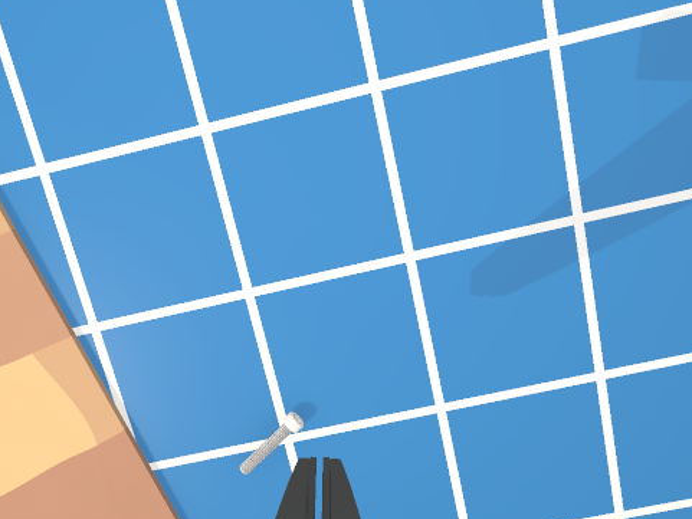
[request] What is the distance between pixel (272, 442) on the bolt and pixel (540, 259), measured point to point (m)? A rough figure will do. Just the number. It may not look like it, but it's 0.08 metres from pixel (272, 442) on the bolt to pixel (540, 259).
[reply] 0.08
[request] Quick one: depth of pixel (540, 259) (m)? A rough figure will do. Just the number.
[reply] 0.15
